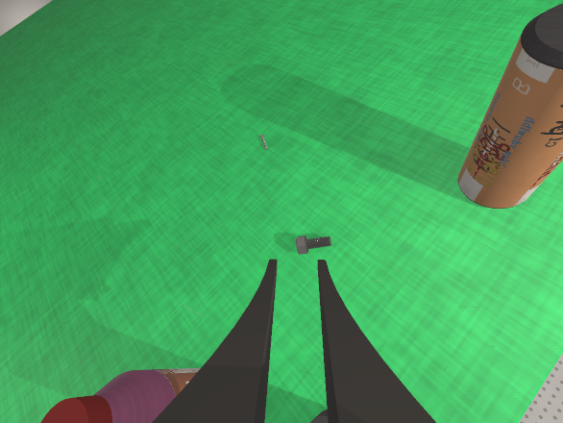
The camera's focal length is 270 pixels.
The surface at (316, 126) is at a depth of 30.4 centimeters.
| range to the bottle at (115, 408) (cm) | 12.6 |
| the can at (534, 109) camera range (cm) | 13.2 |
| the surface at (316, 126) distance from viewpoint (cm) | 30.4 |
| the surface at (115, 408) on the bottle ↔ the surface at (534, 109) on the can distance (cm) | 24.6 |
